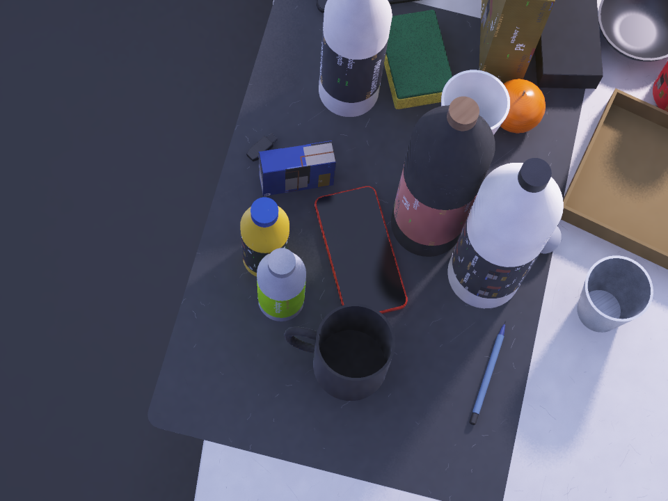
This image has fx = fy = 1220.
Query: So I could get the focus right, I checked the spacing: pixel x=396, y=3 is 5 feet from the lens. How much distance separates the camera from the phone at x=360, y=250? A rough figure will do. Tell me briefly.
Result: The camera is 5 feet from the phone at x=360, y=250.
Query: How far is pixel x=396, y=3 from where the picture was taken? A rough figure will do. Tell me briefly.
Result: Based on your figure, 5 feet.
